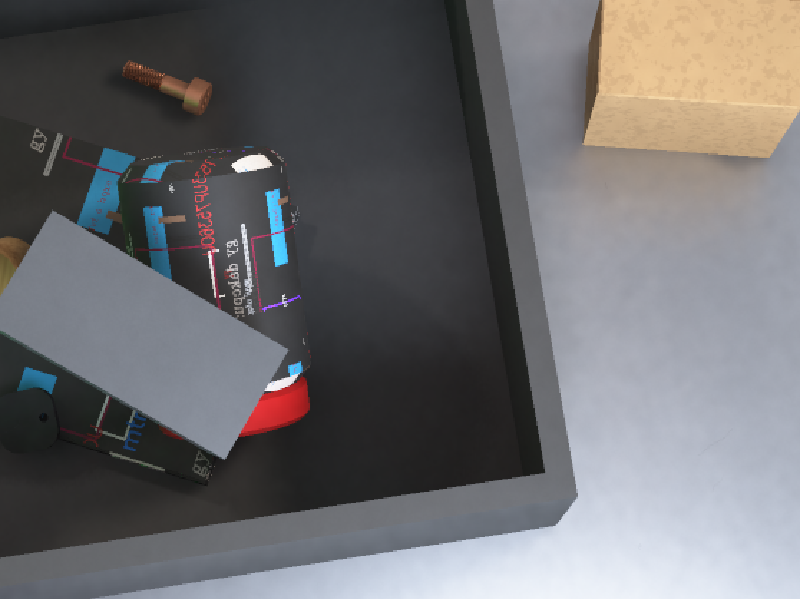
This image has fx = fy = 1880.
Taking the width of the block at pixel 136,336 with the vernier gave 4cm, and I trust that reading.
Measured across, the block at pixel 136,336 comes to 4cm.
